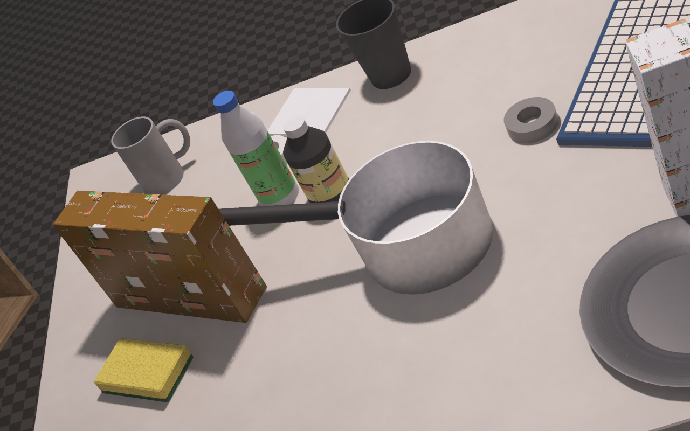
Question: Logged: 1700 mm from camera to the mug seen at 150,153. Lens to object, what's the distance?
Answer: 1700 mm

